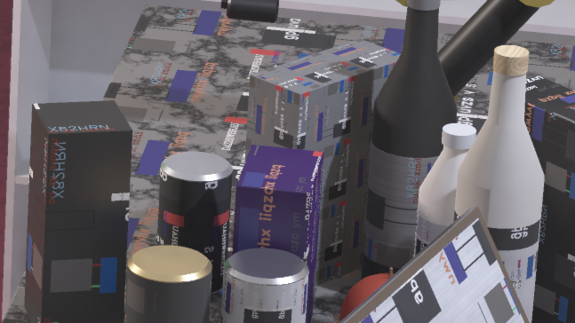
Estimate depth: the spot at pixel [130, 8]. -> 16.4 feet
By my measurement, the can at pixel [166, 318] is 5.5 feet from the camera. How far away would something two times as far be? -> 11 feet
